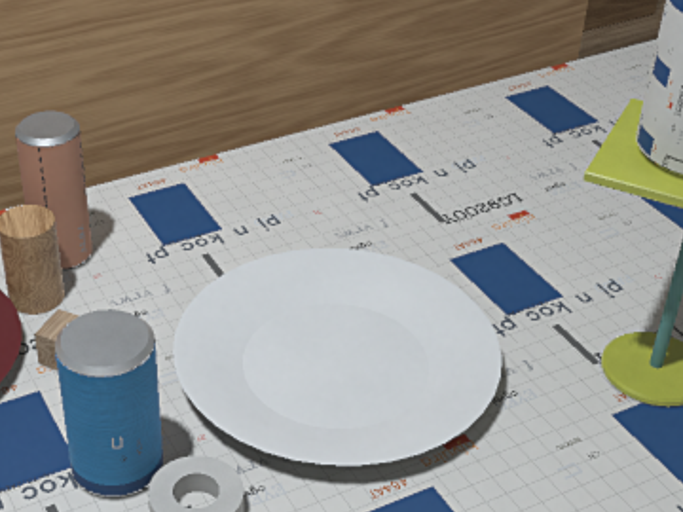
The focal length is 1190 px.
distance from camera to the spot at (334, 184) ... 115.3 cm
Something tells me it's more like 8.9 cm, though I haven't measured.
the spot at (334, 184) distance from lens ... 115.3 cm
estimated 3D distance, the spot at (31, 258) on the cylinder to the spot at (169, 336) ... 12.8 cm
